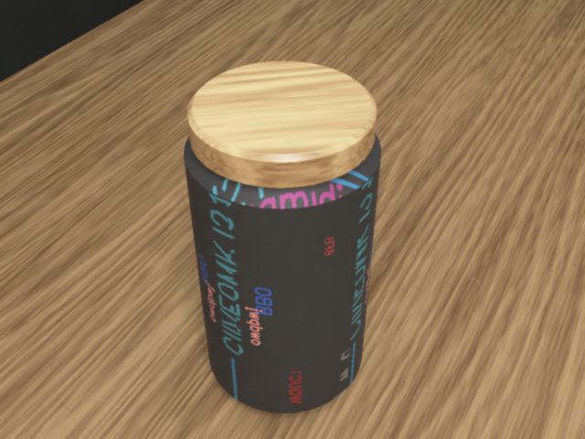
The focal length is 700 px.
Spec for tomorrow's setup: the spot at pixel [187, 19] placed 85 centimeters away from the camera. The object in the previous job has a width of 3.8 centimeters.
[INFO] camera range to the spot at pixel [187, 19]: 67.8 centimeters
